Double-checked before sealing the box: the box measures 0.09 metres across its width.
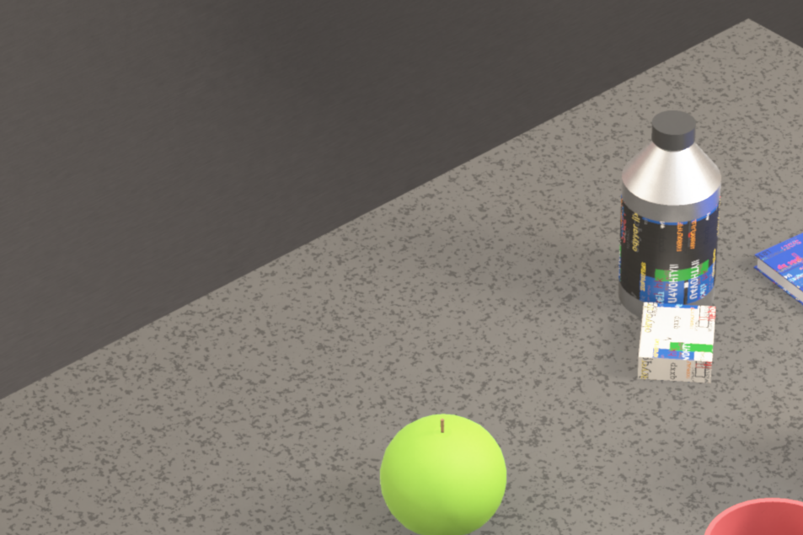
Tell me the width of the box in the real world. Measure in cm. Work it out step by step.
Real span ≈ 9.0 cm (given)
No estimate is needed, so the answer is 9.0 cm.
